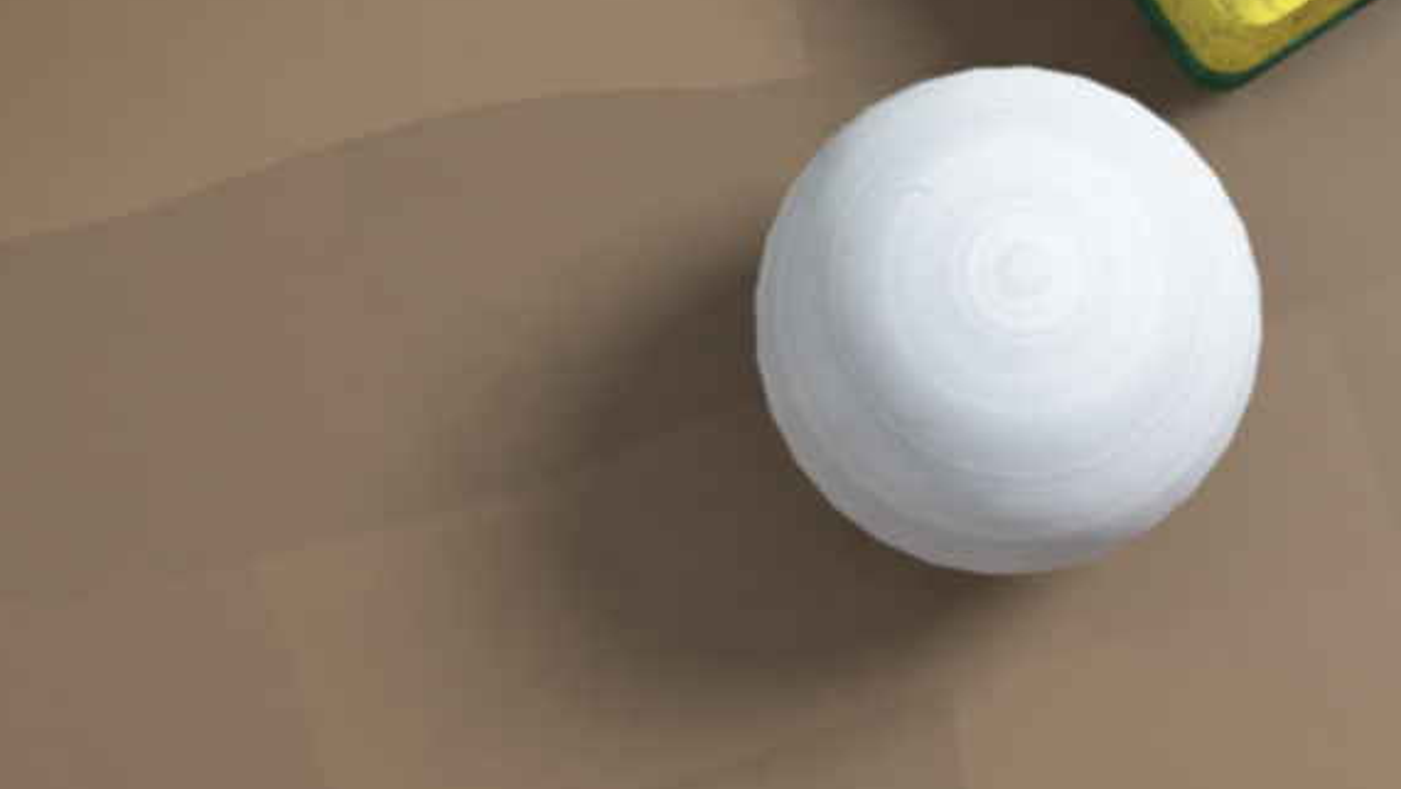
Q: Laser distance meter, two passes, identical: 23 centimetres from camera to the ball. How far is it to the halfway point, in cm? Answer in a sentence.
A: It works out to 11.5 centimetres.
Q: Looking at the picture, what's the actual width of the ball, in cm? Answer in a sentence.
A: The width of the ball is 3.3 centimetres.
